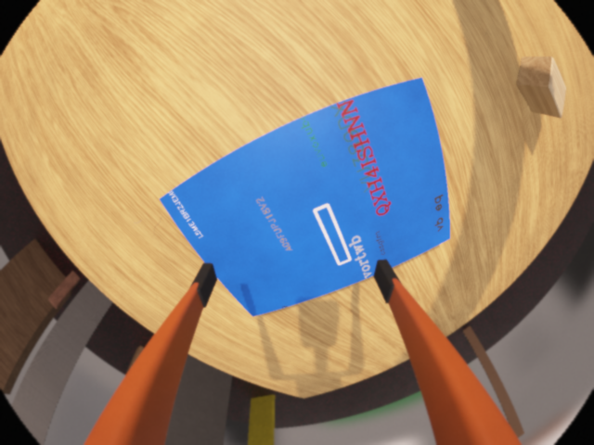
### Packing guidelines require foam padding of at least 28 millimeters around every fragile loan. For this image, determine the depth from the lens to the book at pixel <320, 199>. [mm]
116

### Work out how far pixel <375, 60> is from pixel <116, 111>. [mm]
169

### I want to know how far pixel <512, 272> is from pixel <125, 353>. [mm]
3080

